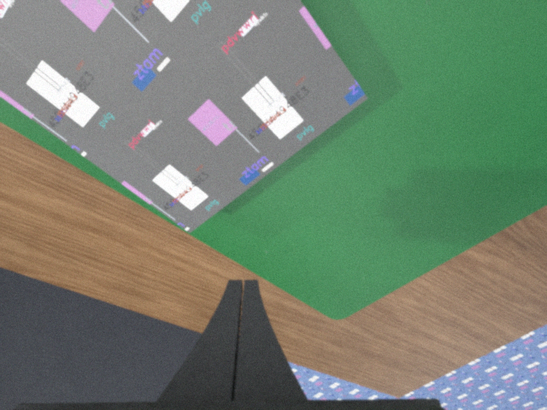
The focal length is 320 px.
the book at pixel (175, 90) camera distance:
14.3 cm
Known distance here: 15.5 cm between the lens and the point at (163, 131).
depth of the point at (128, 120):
15.1 cm
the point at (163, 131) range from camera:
15.5 cm
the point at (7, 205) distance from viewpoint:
21.6 cm
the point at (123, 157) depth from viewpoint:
16.3 cm
